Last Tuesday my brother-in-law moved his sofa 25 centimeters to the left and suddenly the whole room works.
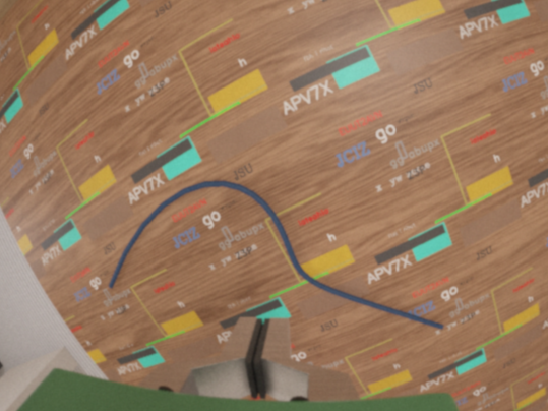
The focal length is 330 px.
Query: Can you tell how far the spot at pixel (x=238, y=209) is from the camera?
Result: 31.5 centimeters
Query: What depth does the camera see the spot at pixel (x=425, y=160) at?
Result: 28 centimeters
